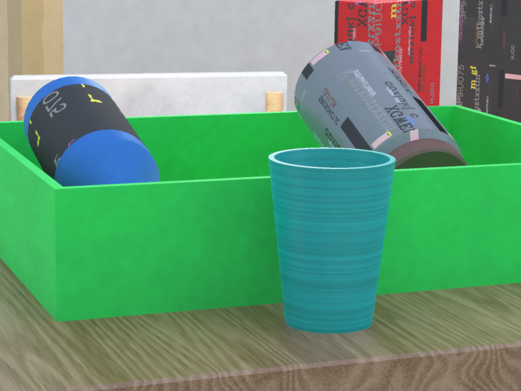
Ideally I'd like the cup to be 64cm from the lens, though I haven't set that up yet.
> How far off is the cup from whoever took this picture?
The range from the camera to the cup is 84.2cm.
